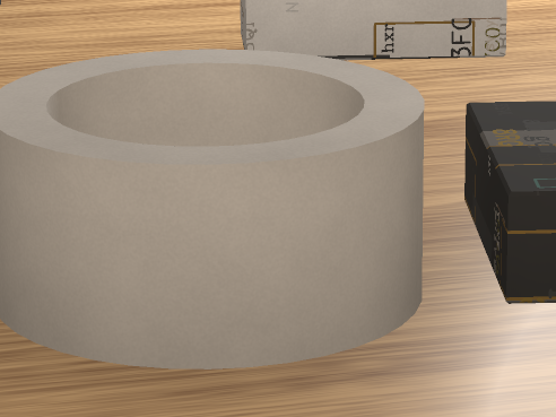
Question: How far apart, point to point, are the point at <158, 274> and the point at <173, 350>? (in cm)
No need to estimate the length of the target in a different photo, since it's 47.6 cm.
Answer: About 1.8 cm.

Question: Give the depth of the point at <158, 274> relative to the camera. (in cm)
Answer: About 56.9 cm from the camera.

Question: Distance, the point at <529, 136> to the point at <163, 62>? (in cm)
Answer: 9.5 cm or so.

